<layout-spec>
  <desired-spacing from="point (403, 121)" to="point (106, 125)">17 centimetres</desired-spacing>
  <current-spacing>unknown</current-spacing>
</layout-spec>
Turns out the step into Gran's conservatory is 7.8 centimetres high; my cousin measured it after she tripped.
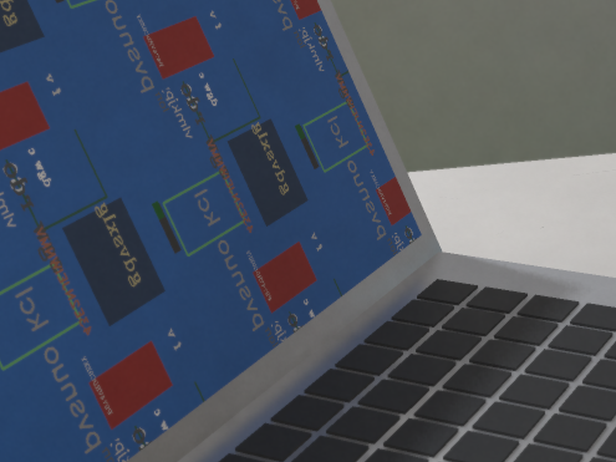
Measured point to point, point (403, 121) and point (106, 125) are 271.2 centimetres apart.
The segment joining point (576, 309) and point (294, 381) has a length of 10.3 centimetres.
